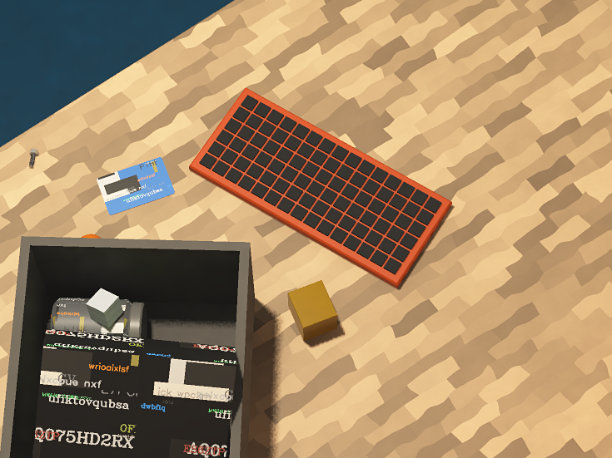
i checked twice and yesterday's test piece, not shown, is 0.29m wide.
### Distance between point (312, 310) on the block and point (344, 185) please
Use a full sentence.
From point (312, 310) on the block to point (344, 185) it is 0.18m.

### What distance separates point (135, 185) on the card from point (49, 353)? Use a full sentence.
Going straight from point (135, 185) on the card to point (49, 353) covers 0.39m.

